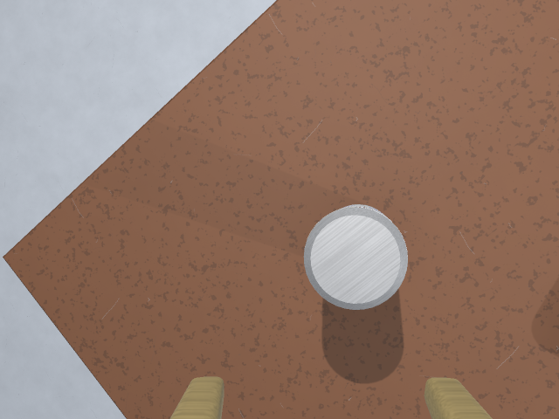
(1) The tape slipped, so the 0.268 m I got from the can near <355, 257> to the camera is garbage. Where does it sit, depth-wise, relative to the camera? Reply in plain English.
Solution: The can near <355, 257> sits about 0.26 m away.
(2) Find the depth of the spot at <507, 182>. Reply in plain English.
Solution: Maybe 0.373 m.
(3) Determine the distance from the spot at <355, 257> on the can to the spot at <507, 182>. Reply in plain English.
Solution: Straight line: 0.176 m.
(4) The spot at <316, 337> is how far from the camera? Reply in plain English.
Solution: About 0.399 m.
